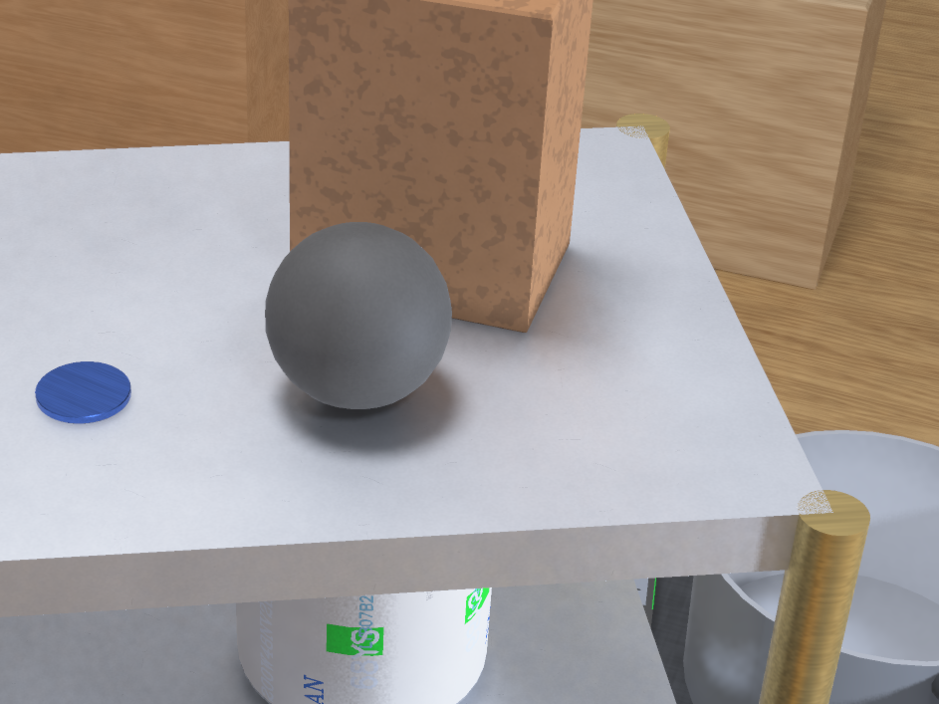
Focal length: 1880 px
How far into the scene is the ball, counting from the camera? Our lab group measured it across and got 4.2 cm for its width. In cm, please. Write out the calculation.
Actual span ≈ 4.2 cm (given)
Endpoints: (265, 315), (451, 315)
Span in pixels = 451 − 265 = 186 px
Depth = focal length × actual span ÷ span in pixels = 1880 × 4.2 ÷ 186 = 42.5 cm
